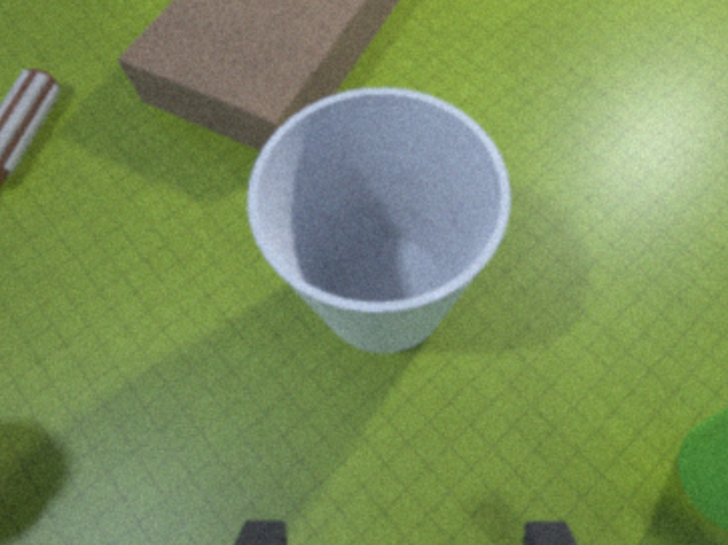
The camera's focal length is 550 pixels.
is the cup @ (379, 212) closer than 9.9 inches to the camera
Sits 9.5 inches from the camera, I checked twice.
Yep.
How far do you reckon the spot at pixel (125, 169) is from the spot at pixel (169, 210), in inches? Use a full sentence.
A string stretched from the spot at pixel (125, 169) to the spot at pixel (169, 210) would measure 1.4 inches.
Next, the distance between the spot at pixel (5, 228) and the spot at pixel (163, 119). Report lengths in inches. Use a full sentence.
The 3D distance between the spot at pixel (5, 228) and the spot at pixel (163, 119) comes to 3.6 inches.
